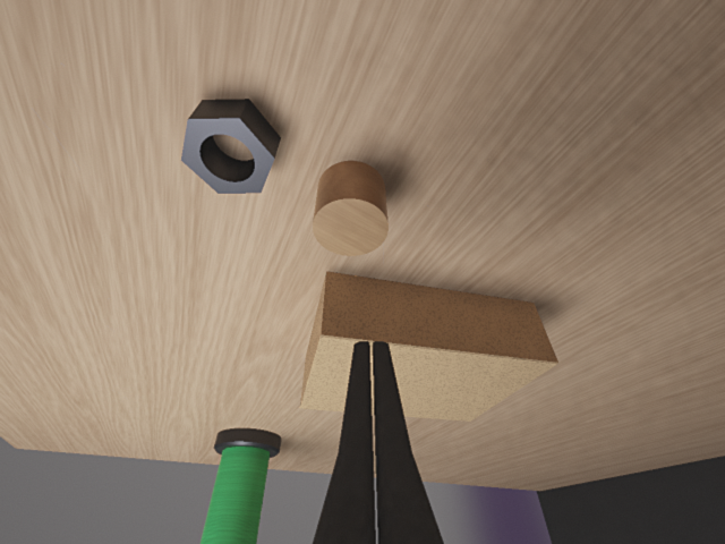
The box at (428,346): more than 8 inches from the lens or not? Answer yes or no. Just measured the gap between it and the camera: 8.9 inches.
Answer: yes
